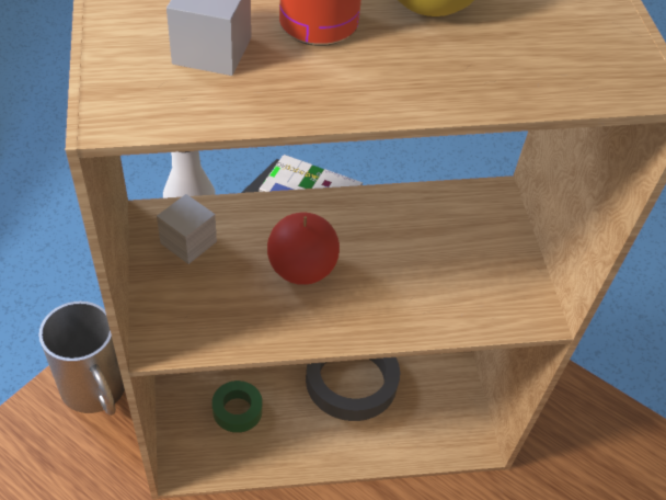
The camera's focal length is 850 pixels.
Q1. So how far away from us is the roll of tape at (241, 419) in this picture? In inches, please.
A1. 36.7

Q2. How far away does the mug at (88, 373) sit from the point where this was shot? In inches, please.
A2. 35.4

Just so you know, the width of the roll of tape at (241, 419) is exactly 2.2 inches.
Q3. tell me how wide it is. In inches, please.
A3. 2.2

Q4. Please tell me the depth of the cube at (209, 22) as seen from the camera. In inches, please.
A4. 20.4

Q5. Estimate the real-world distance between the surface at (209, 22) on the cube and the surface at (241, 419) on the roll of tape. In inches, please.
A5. 20.2

